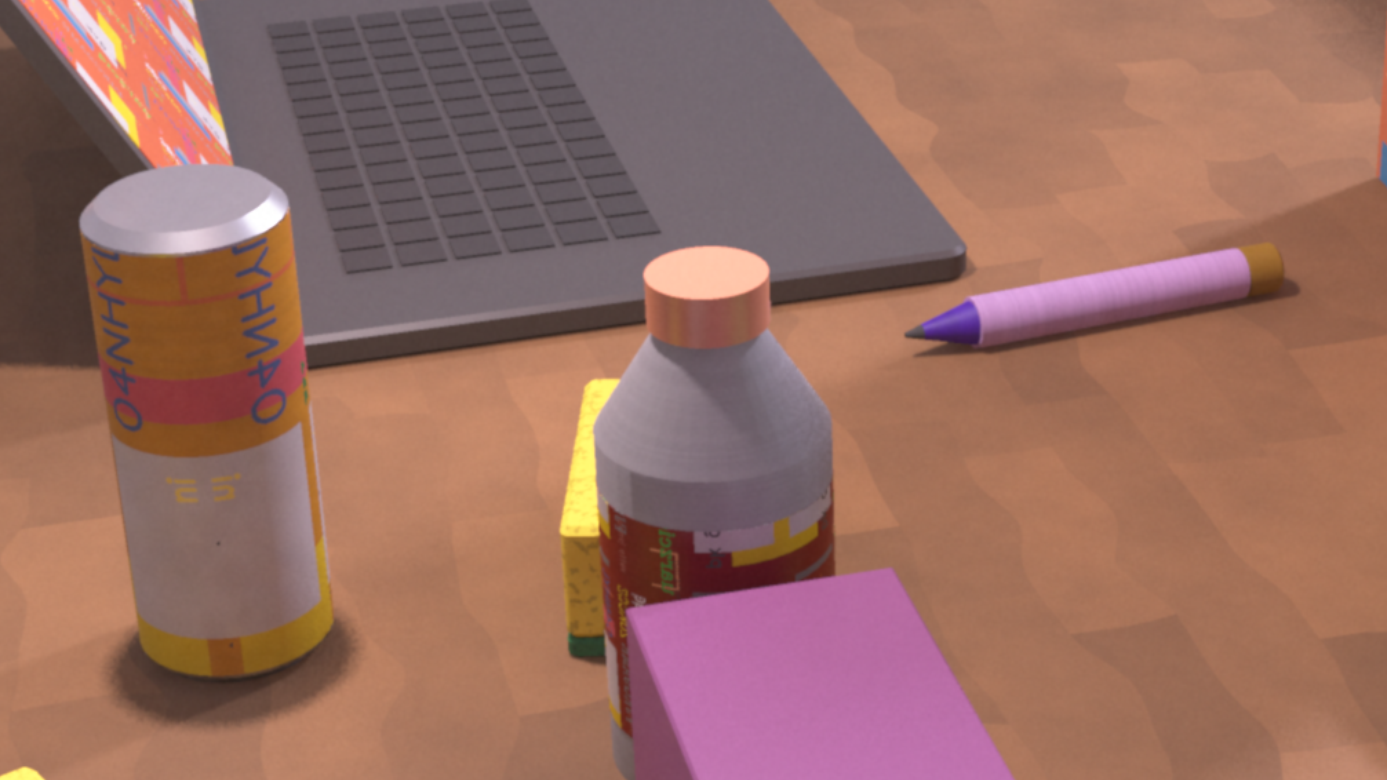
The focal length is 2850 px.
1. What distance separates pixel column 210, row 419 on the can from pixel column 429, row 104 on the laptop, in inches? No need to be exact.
A string stretched from pixel column 210, row 419 on the can to pixel column 429, row 104 on the laptop would measure 16 inches.
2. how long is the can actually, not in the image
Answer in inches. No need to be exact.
Along its longest axis, the can measures 5 inches.
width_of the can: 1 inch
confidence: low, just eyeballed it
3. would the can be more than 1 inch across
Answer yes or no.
Yes.
